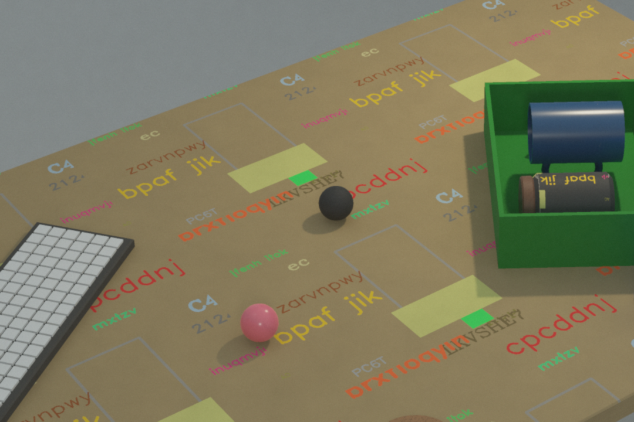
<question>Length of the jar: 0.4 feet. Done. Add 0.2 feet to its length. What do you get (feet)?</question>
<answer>0.6 feet.</answer>
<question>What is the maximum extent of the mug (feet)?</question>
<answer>Roughly 0.4 feet.</answer>
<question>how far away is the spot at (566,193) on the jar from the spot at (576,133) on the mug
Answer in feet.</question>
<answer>Roughly 0.3 feet.</answer>
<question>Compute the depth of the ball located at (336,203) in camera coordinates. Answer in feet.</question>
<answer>Roughly 7.4 feet.</answer>
